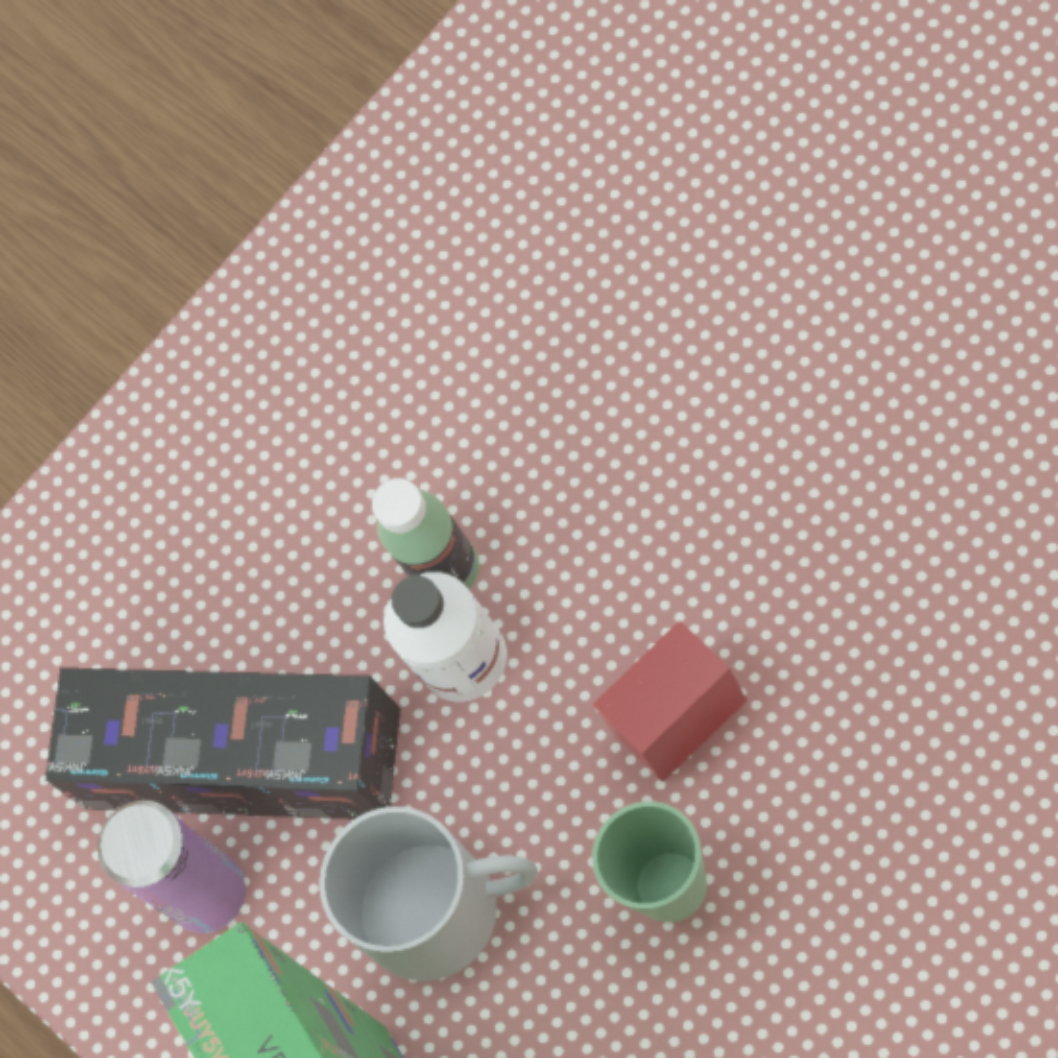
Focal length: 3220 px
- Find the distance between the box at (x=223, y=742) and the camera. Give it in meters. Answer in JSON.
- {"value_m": 1.98}
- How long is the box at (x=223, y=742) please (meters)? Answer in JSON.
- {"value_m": 0.22}
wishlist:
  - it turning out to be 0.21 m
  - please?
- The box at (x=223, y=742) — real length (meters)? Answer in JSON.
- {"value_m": 0.22}
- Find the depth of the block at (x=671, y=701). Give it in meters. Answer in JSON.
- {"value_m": 1.93}
